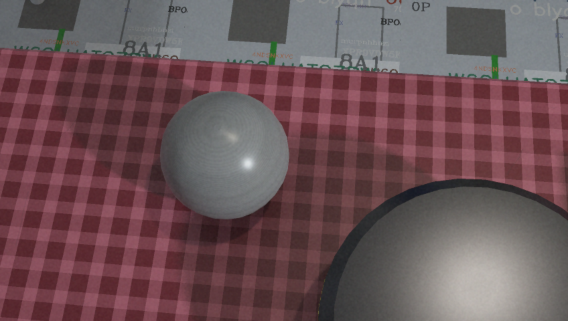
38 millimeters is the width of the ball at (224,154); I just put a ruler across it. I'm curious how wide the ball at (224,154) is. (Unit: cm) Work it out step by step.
True span ≈ 3.8 cm (as stated)
So the width is 3.8 cm.
